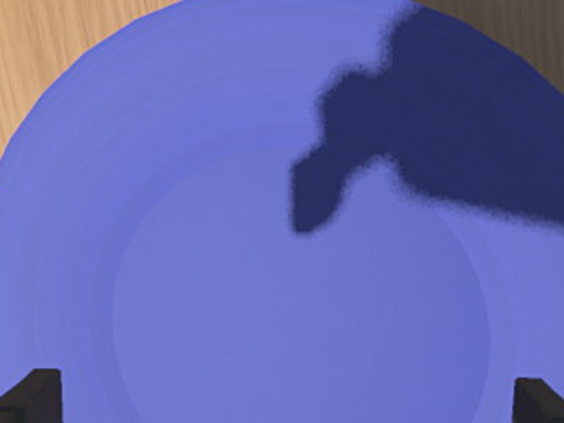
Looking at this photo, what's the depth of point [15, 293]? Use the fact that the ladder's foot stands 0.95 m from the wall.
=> Roughly 0.25 m.
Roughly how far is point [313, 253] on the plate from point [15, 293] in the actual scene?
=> Roughly 0.12 m.
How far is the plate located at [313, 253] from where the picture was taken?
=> Roughly 0.23 m.
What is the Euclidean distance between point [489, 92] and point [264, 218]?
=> Roughly 0.09 m.
